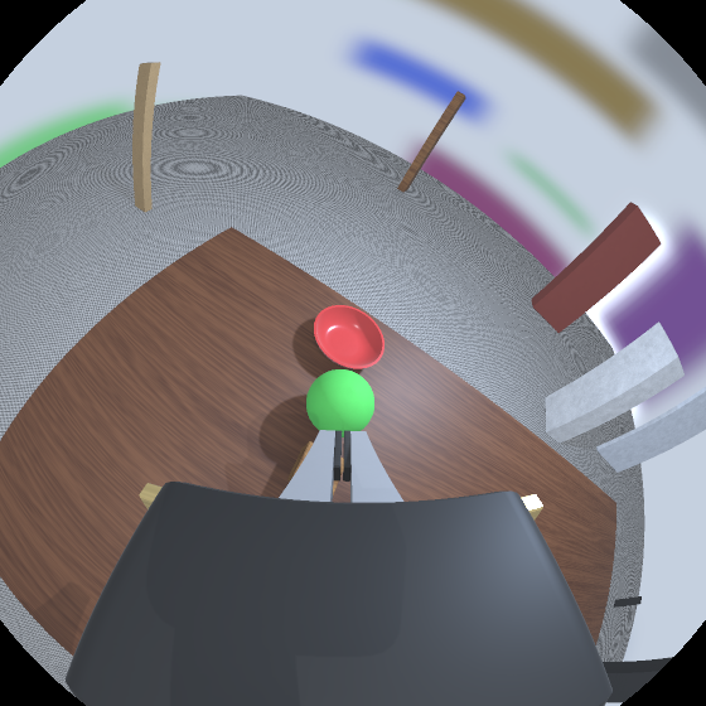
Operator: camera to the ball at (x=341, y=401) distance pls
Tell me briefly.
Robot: Measured from the camera, the ball at (x=341, y=401) is 0.232 m away.
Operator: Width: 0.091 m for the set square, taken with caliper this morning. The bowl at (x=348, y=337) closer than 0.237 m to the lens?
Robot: no
